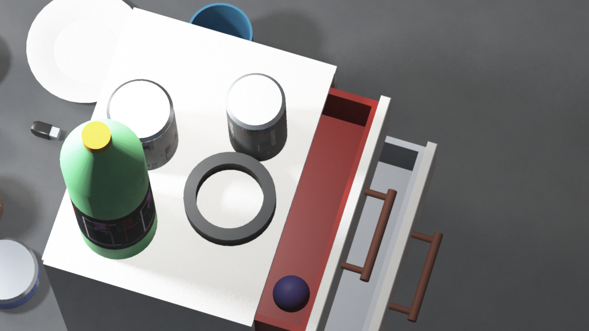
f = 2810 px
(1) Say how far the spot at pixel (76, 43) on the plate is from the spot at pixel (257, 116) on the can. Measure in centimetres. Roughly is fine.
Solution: 59 centimetres
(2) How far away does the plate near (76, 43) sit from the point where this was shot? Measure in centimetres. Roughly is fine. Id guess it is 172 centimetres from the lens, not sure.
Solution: 360 centimetres
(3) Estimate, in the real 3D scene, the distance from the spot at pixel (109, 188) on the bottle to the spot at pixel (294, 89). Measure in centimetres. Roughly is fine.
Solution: 36 centimetres
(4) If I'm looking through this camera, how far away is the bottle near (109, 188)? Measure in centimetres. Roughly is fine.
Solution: 291 centimetres
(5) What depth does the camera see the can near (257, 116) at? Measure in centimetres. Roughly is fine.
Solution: 307 centimetres
